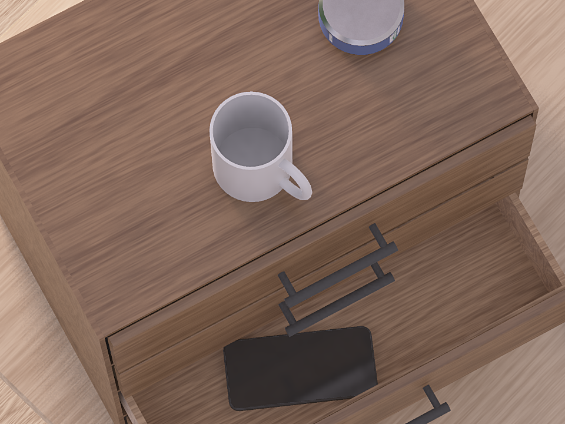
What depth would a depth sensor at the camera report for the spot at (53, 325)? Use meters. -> 3.43
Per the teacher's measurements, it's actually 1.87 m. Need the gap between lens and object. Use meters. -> 1.87
